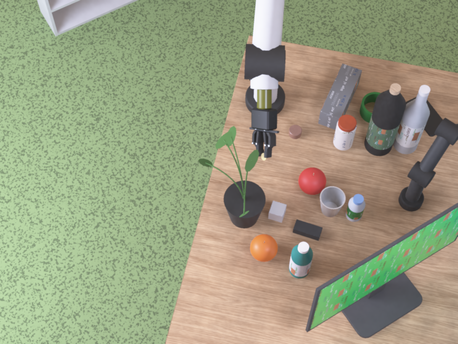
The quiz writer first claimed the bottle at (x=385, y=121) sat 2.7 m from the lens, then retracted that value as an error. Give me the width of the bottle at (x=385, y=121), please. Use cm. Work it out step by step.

Depth ≈ 239.3 cm
Opposite edges: (371, 114), (399, 124)
Size in pixels = √((399 - 371)² + (124 - 114)²) = 30 px
Focal length ≈ 810 px
Real size = depth × size in pixels / focal length = 239.3 × 30 / 810 = 8.9 cm
